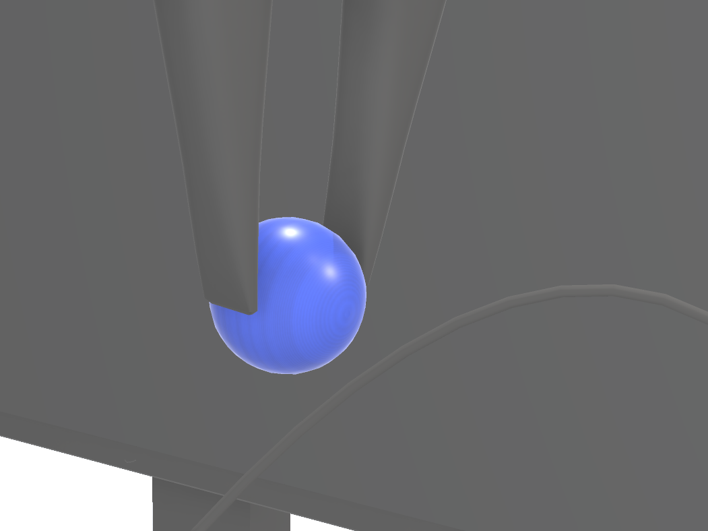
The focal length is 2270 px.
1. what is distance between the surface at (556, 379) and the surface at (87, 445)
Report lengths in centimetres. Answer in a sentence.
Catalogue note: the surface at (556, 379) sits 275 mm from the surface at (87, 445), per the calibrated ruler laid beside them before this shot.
I get 27.5 centimeters.
